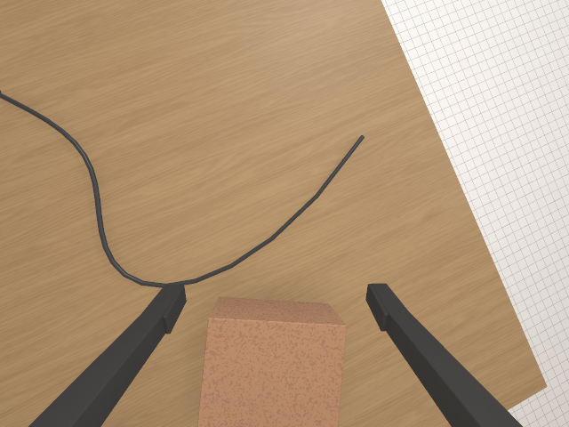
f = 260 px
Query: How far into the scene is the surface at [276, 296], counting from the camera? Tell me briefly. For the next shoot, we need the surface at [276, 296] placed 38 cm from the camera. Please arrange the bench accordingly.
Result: Roughly 29 cm from the viewpoint.
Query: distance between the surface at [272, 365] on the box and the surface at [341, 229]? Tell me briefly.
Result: Estimated: 16 cm.
